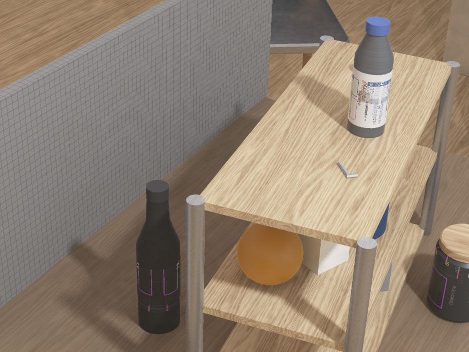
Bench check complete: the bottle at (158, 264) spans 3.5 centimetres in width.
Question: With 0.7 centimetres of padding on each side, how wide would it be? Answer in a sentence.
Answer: That would be 4.9 centimetres.

